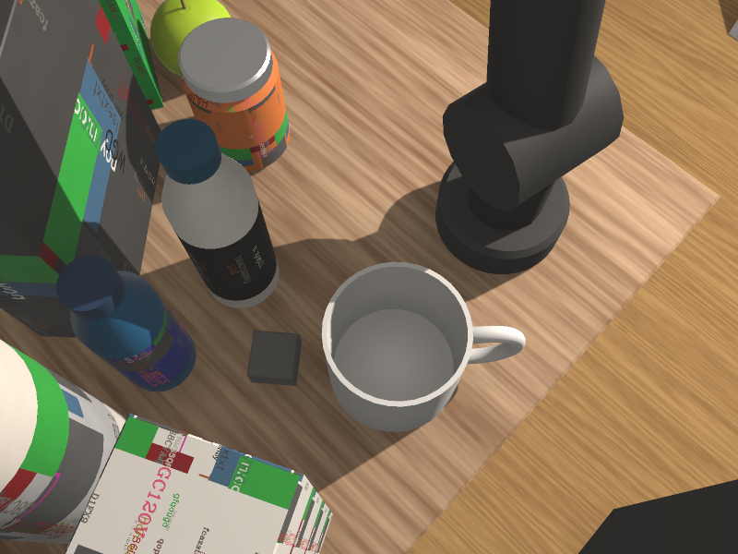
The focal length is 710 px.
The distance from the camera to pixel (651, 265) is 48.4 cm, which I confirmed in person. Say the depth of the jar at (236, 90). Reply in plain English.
The camera is 42.6 cm from the jar at (236, 90).
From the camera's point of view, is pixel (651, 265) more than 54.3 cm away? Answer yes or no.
no
